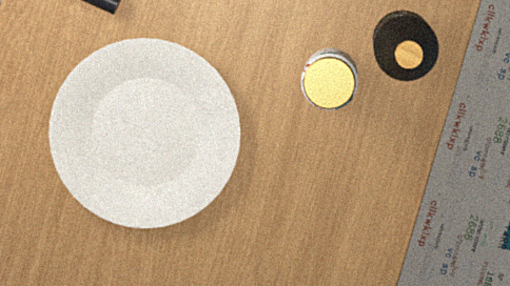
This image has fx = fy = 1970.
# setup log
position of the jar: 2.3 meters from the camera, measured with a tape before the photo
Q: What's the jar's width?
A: 0.07 meters
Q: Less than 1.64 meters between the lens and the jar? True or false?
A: false
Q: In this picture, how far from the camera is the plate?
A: 2.44 meters
